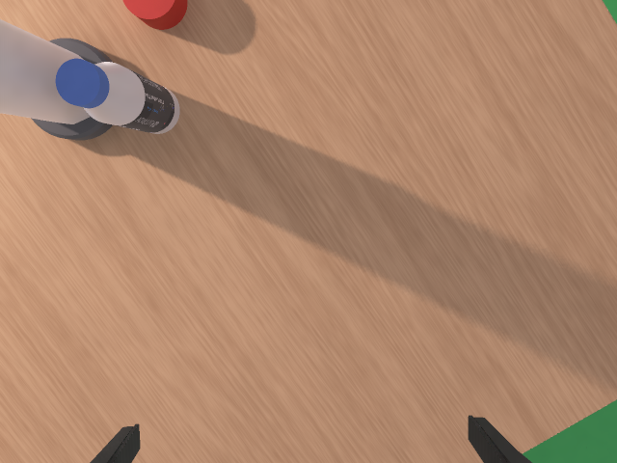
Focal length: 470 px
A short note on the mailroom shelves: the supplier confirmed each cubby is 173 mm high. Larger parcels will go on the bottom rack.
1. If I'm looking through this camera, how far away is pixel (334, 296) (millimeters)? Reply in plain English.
It's 460 millimeters away.
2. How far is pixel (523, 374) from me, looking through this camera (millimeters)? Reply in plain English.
Approximately 459 millimeters.
